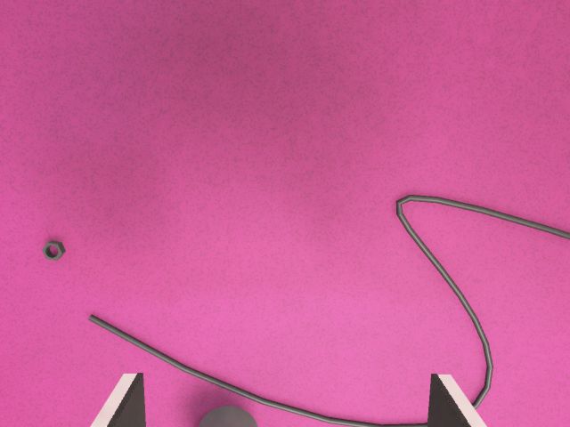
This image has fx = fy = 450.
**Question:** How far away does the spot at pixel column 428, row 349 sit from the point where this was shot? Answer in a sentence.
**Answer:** The spot at pixel column 428, row 349 has a depth from the camera of 26.9 cm.

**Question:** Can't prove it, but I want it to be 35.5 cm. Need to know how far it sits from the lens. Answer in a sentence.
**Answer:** Measured from the camera, the spot at pixel column 428, row 349 is 26.9 cm away.

